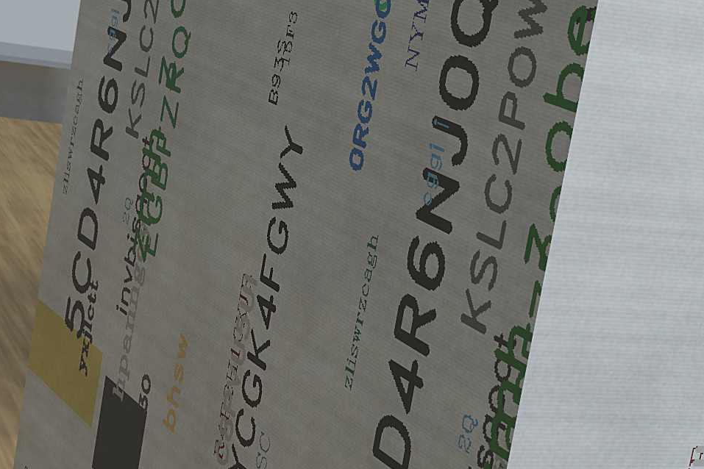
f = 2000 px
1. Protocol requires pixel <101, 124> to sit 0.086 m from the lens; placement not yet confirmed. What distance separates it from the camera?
0.43 m
